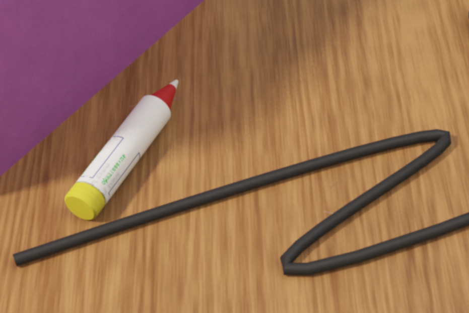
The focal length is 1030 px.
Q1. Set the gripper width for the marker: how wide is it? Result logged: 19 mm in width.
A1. 19 mm

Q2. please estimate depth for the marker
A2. ~562 mm

